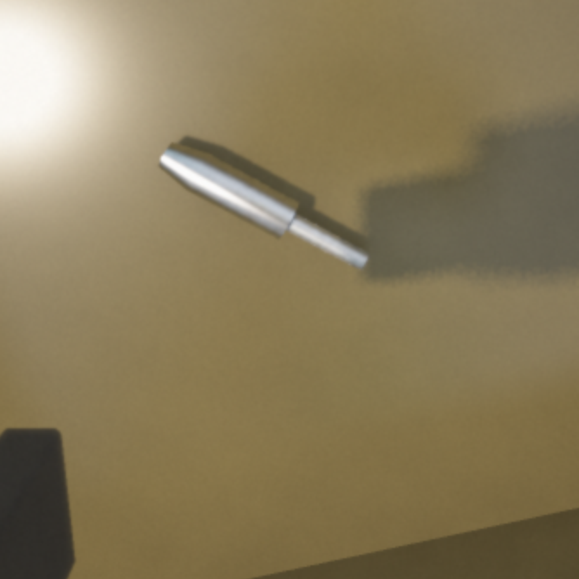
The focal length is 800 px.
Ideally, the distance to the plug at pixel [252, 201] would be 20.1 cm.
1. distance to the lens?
15.6 cm
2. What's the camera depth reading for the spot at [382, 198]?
16.2 cm
